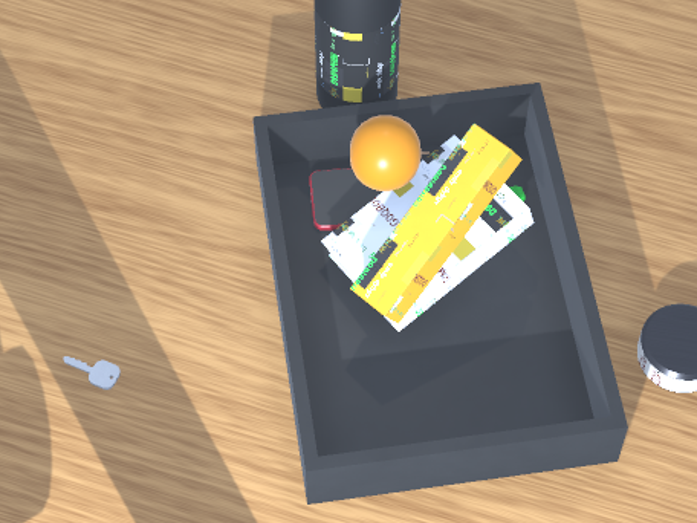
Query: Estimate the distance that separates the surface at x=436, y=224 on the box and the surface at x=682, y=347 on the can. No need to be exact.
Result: 0.3 metres
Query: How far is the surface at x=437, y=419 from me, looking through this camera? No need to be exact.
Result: 1.7 metres
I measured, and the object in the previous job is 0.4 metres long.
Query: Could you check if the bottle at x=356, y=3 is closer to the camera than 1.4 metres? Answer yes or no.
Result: no
